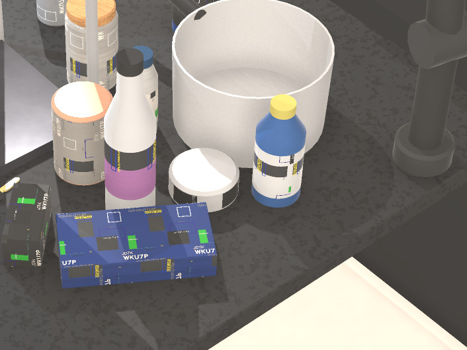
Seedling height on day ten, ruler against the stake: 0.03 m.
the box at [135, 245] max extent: 0.18 m
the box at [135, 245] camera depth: 1.74 m
